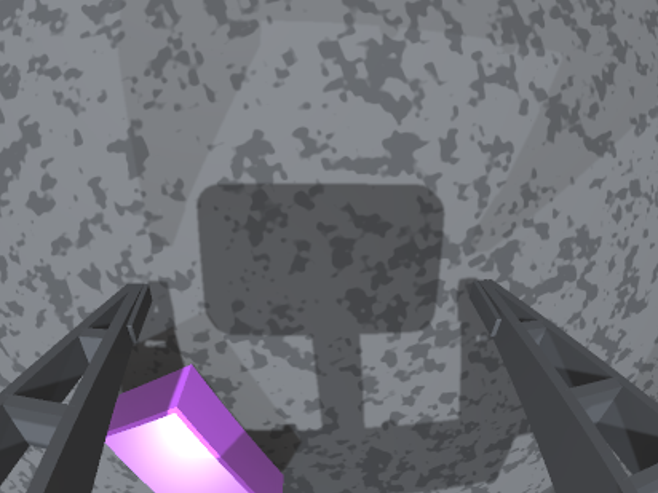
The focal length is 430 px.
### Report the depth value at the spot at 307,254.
Roughly 127 mm from the viewpoint.

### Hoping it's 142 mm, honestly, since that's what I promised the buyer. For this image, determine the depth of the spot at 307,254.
I'd estimate 127 mm.

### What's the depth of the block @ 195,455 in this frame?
It's 118 mm away.

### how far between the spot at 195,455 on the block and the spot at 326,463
~59 mm

